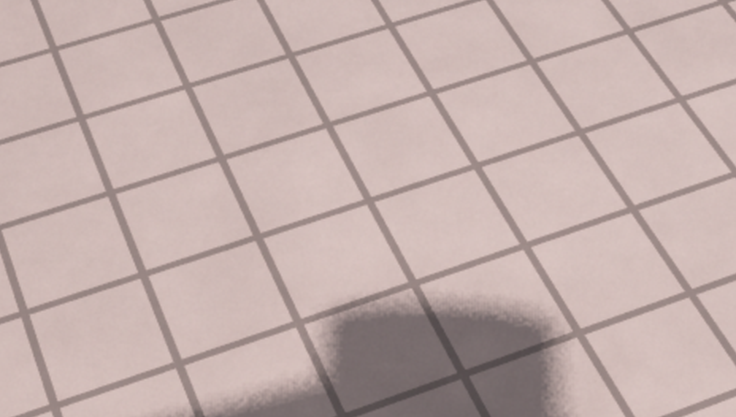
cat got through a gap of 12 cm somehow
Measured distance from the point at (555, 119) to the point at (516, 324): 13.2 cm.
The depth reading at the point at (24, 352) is 73 cm.
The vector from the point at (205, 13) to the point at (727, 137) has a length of 28.7 cm.
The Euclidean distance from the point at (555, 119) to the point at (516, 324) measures 13.2 cm.
